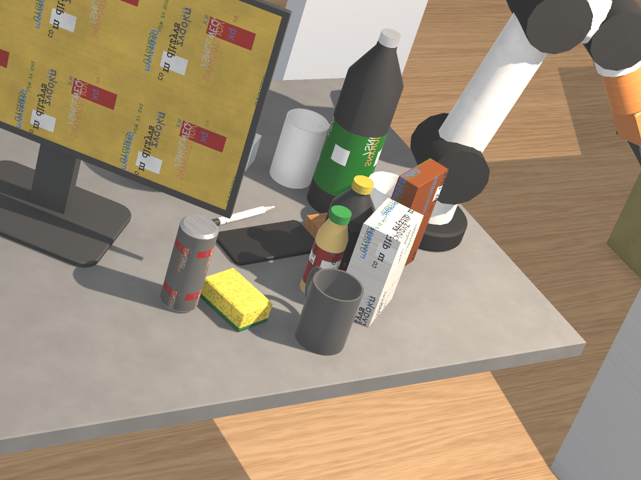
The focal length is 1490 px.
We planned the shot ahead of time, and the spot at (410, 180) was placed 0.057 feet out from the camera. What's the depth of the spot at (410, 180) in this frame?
I think there's been a mix-up: it looks like 7 feet, not 0.057 feet.
